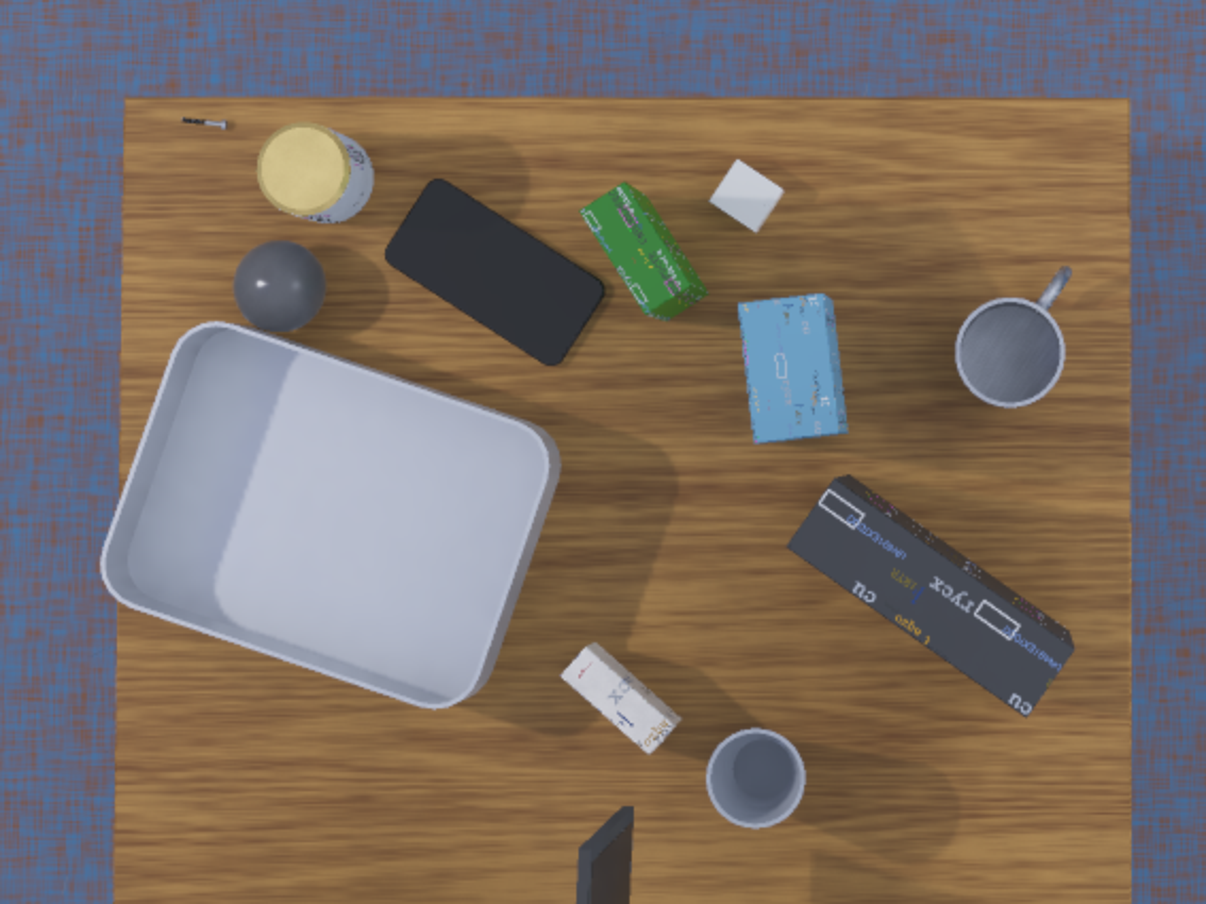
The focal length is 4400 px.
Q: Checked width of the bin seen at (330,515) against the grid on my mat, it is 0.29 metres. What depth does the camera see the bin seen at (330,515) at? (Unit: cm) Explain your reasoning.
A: Actual span = 29.0 cm (your figure)
Endpoints: (139, 449), (521, 580)
Span in pixels = √((521 − 139)² + (580 − 449)²) = 404 px
Distance = focal length × actual span / span in pixels = 4400 × 29.0 / 404 = 315.8 cm
